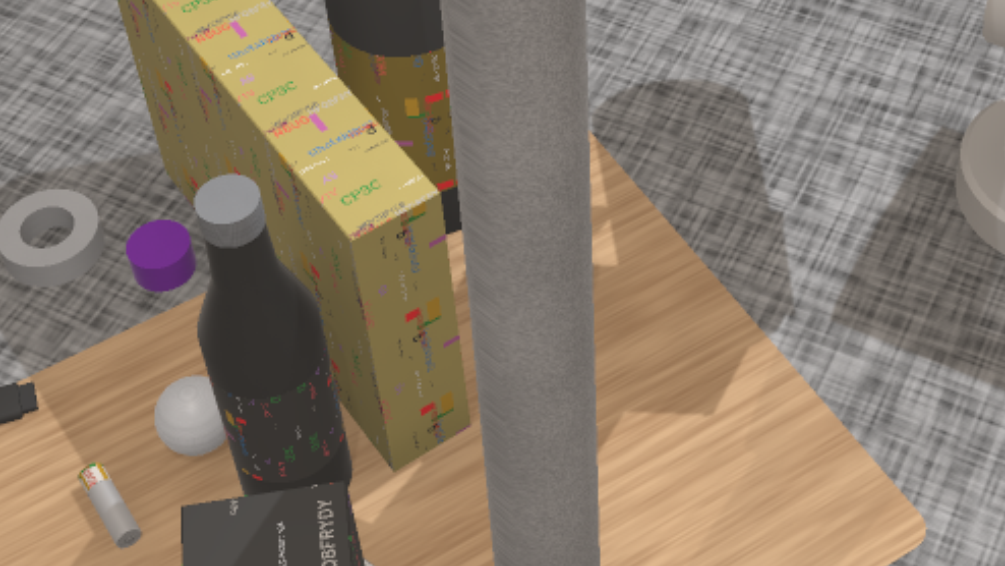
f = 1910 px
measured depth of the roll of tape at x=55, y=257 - 112.4 cm
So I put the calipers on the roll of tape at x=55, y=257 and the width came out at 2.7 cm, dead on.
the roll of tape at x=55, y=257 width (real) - 2.7 cm
